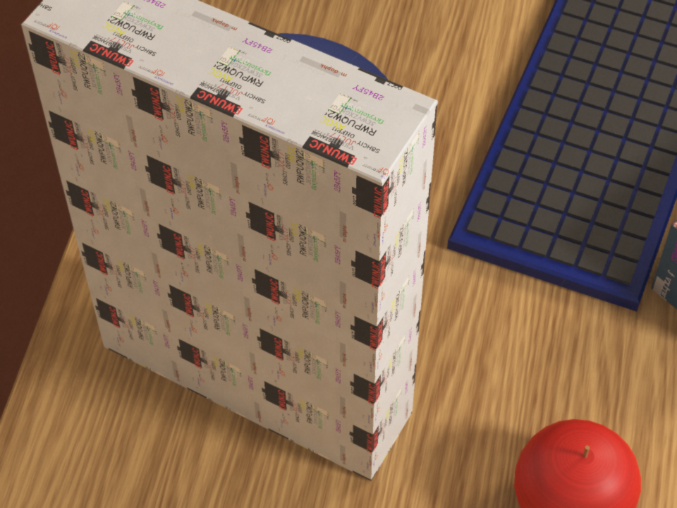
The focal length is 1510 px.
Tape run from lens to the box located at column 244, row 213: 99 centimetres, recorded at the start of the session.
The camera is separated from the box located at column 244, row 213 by 99 centimetres.
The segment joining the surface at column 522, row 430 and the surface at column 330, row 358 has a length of 23 centimetres.
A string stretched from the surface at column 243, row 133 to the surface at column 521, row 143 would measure 51 centimetres.
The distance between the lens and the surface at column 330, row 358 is 108 centimetres.
